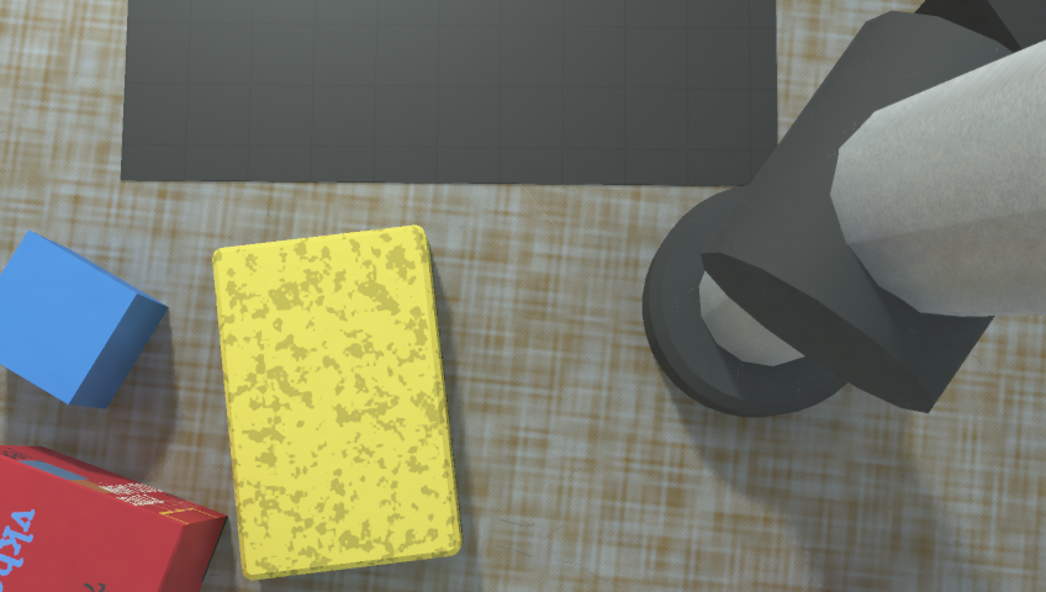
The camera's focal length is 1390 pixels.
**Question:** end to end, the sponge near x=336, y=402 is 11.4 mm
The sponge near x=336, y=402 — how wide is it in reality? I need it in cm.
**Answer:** It measures about 7.5 centimeters.

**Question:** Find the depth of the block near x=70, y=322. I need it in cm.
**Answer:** Somewhere near 46.3 centimeters.

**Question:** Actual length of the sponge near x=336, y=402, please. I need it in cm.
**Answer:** 11.4 mm can't be right. It looks like about 11.4 centimeters.

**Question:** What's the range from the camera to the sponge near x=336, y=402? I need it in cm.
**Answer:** Somewhere near 47.5 centimeters.

